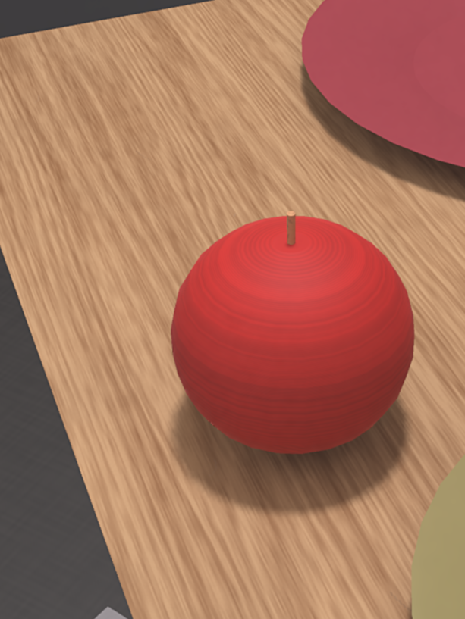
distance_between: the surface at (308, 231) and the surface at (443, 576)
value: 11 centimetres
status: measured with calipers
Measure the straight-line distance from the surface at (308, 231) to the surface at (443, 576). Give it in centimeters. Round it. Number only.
11
